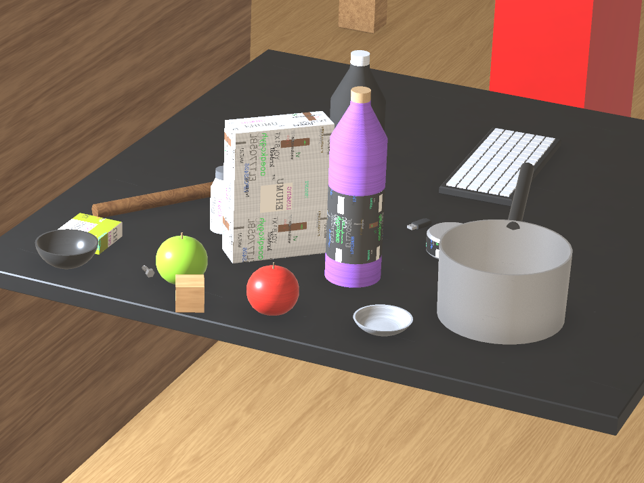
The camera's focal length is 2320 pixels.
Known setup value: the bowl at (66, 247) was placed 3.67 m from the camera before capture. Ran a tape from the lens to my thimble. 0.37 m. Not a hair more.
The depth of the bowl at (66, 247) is 3.67 m.
